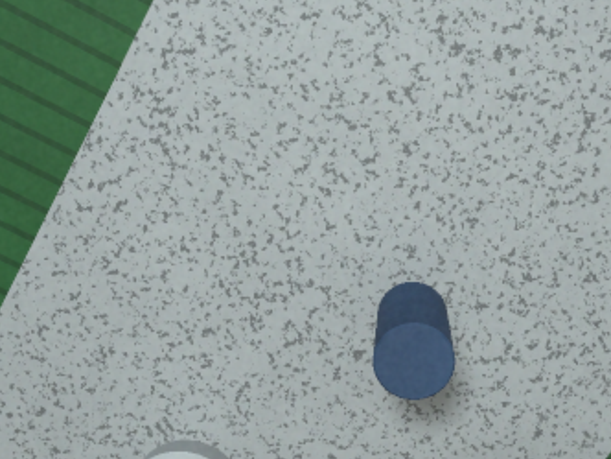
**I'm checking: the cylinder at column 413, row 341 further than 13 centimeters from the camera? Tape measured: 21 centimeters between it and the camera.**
Yes

